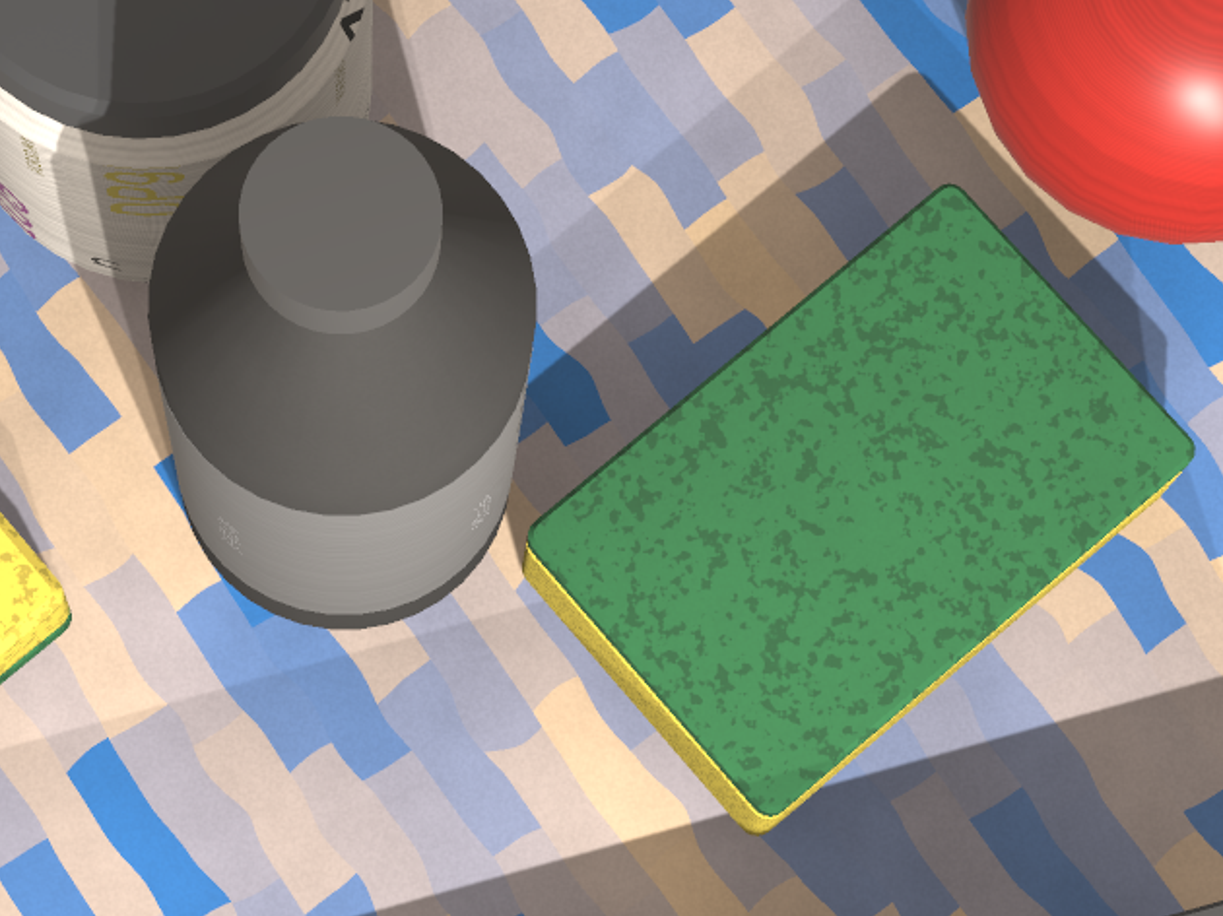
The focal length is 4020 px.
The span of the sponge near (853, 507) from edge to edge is 7cm.
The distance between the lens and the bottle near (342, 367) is 61cm.
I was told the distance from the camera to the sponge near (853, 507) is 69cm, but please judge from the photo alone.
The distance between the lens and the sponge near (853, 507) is 72cm.
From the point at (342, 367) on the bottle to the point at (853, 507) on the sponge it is 14cm.
